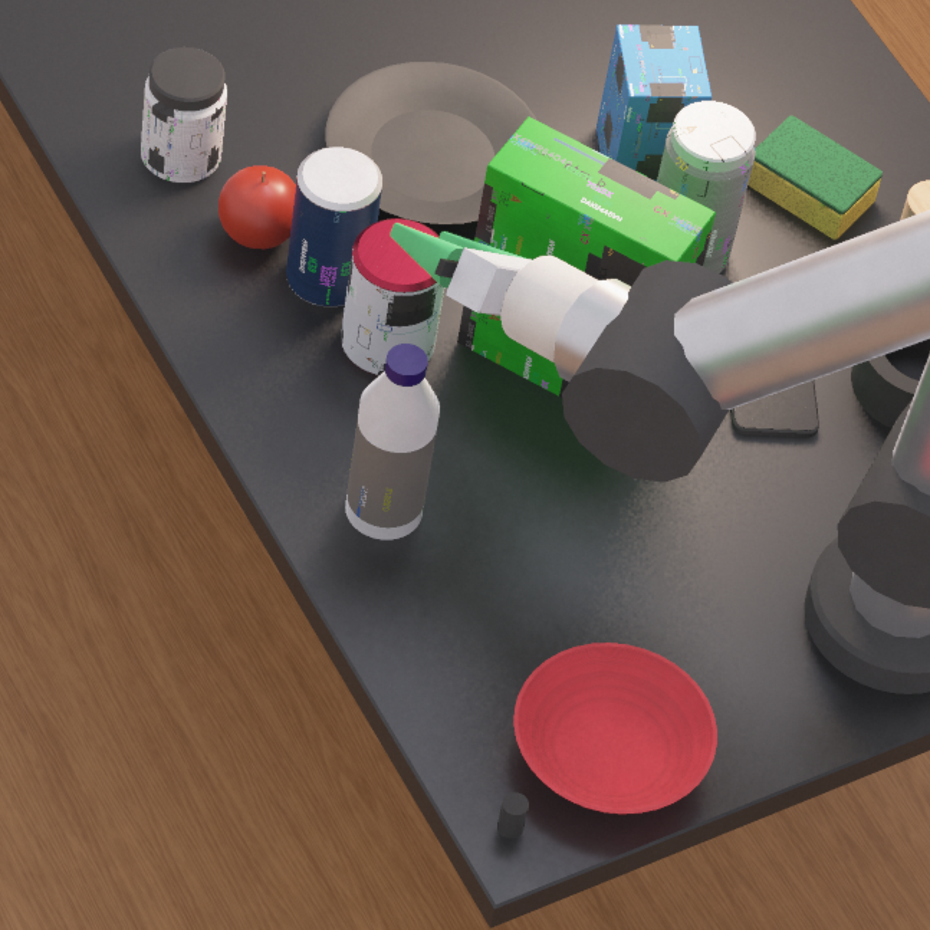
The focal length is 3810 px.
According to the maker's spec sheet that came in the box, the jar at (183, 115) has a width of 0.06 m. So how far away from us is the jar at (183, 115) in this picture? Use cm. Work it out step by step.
Real size = 6.0 cm (given)
Opposite edges: (144, 112), (223, 117)
Size in pixels = √((223 − 144)² + (117 − 112)²) = 79 px
Depth = focal length × real size / size in pixels = 3810 × 6.0 / 79 = 289.4 cm
